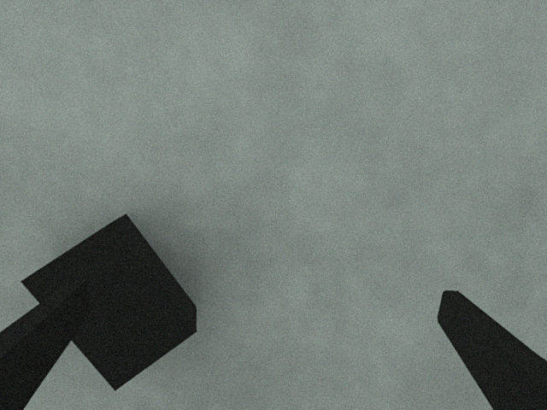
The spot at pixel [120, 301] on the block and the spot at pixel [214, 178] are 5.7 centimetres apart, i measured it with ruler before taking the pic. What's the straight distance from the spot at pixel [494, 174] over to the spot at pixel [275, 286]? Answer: 12 centimetres
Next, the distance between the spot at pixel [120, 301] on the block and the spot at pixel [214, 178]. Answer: 5.7 centimetres
